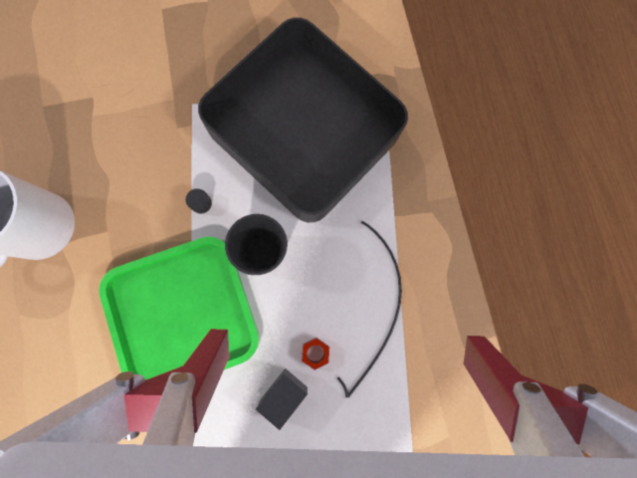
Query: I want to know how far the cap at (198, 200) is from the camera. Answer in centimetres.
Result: I'd estimate 48.2 centimeters.
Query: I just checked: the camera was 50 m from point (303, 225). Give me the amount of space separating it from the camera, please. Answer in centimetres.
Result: Roughly 50.5 centimeters. The 50 m figure must have the wrong number or unit.
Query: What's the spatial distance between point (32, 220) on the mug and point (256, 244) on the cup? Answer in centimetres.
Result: They're about 24.2 centimeters apart.
